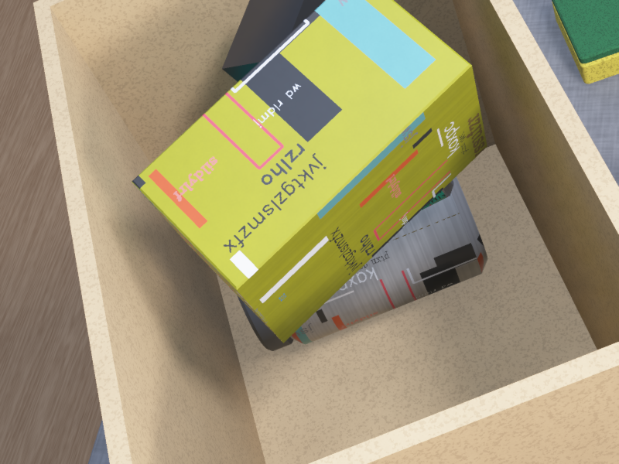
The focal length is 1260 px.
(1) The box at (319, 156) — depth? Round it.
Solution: Around 48 centimetres.
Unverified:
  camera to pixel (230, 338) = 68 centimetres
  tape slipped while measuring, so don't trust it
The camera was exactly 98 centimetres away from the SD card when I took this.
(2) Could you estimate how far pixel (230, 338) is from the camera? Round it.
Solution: Around 72 centimetres.
